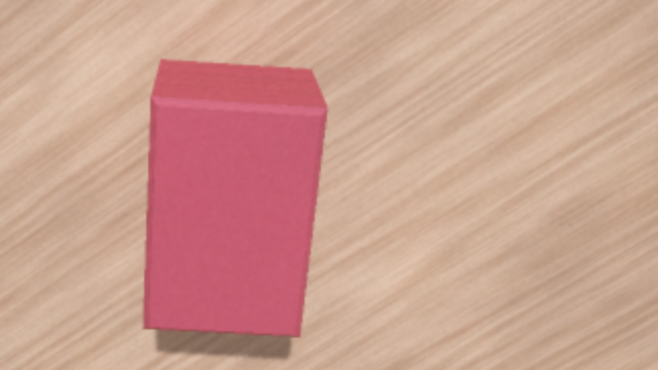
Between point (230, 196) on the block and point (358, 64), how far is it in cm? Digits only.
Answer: 4.9
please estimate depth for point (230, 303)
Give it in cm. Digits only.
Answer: 17.8
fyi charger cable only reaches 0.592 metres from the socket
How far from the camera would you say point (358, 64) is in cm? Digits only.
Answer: 19.7
